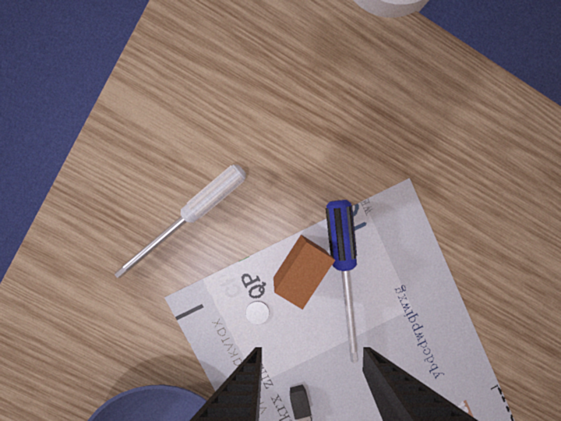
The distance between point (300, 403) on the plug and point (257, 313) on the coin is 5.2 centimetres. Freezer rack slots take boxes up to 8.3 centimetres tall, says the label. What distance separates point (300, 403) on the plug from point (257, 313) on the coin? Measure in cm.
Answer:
Based on your figure, 5.2 cm.
